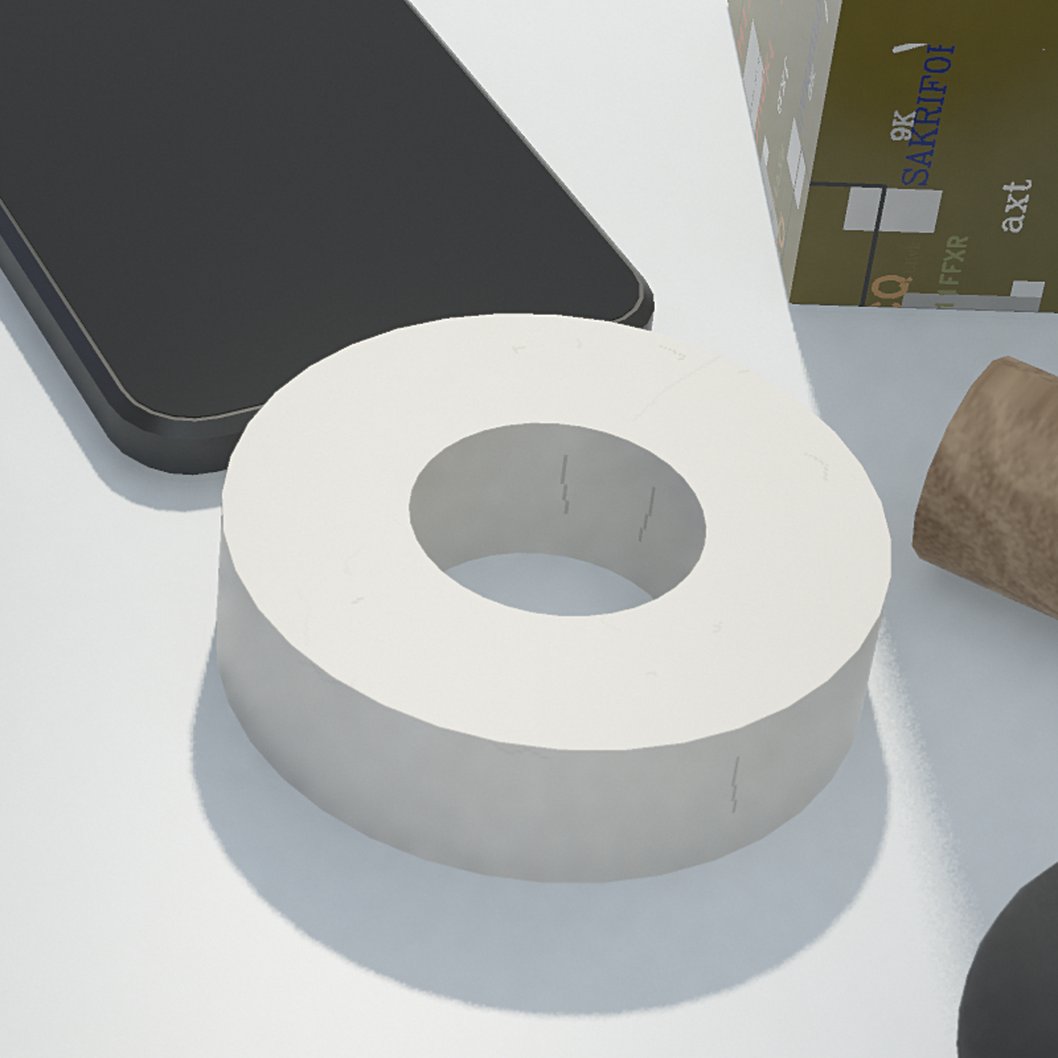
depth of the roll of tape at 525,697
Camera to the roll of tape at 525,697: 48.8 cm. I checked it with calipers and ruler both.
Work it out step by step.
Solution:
Distance = 48.8 cm (given)
So the depth is 48.8 cm.
